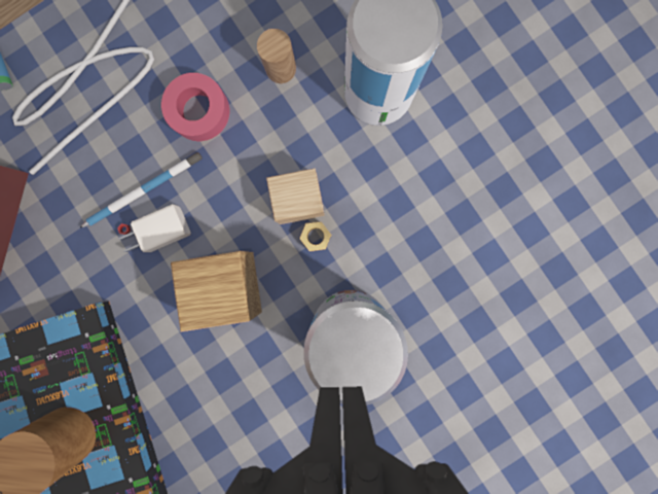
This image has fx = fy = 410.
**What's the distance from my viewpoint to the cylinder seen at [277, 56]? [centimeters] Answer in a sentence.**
Seen from the camera, the cylinder seen at [277, 56] lies at a depth of 36.3 centimeters.

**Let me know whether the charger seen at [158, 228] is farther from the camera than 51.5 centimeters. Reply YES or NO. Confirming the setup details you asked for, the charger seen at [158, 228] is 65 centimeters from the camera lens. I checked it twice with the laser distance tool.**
YES

